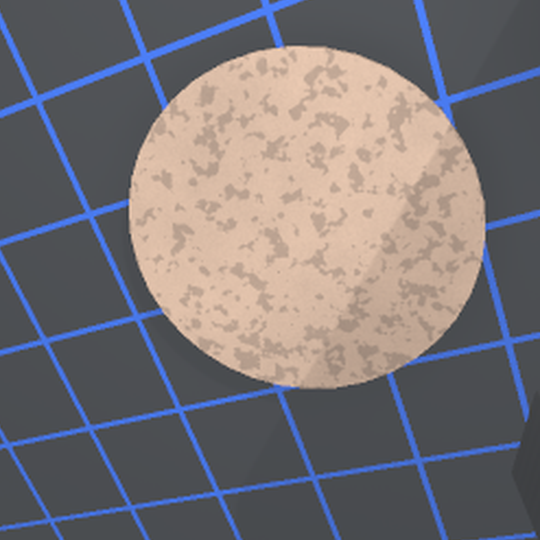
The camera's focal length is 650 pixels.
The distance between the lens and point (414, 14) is 152 millimetres.
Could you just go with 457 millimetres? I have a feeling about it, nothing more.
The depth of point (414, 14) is 152 millimetres.
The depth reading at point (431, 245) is 169 millimetres.
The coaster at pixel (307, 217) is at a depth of 173 millimetres.
